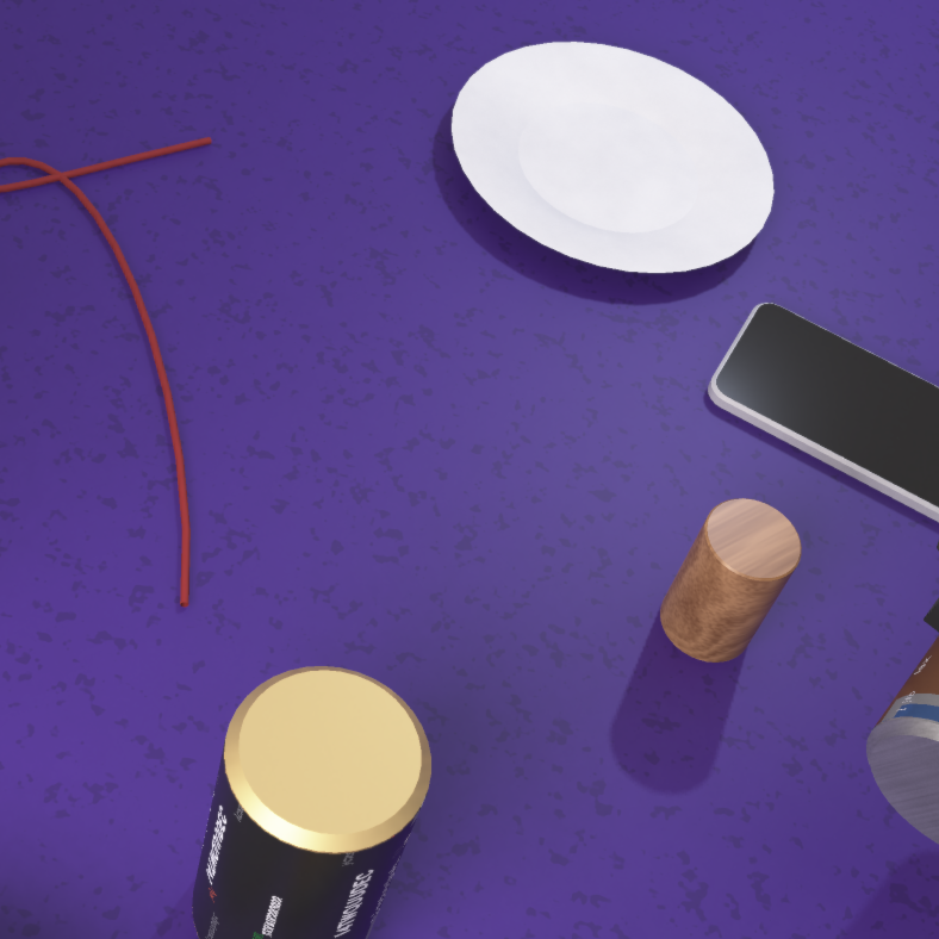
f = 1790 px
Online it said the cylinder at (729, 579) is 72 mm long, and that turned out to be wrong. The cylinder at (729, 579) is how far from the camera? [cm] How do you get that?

Physical size ≈ 7.4 cm
Edge pixels: (687, 654), (772, 506)
Size in pixels = sqrt((772 - 687)^2 + (654 - 506)^2) = 171 px
Depth = focal length * physical size / size in pixels = 1790 * 7.4 / 171 = 77.5 cm
